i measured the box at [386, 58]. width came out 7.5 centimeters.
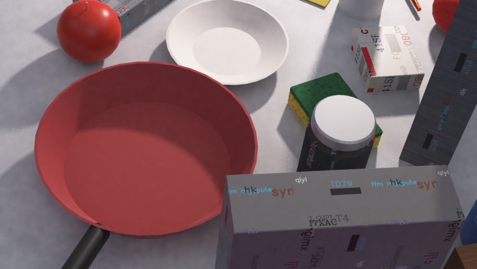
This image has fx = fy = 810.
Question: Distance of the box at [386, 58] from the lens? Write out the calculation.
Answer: Real span ≈ 7.5 cm (given)
Opposite edges: (355, 60), (417, 56)
Span in the image = √((417 - 355)² + (60 - 56)²) = 62 px
Depth = focal length · real span / span in the image = 810 · 7.5 / 62 = 98.0 cm
